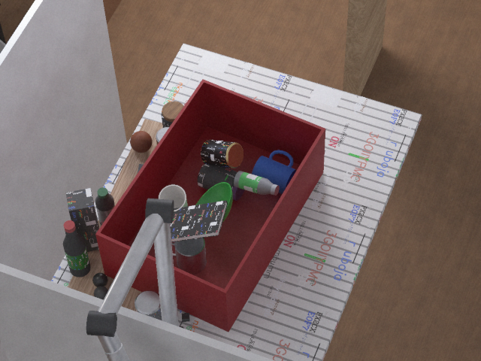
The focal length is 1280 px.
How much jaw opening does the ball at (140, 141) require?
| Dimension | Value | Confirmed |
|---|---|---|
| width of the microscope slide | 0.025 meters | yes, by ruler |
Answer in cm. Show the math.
Distance from the camera ≈ 383.3 cm
Endpoints: (130, 141), (151, 141)
Apparent size = 151 - 130 = 21 px
True size = distance from the camera × apparent size / focal length = 383.3 × 21 / 1280 = 6.3 cm
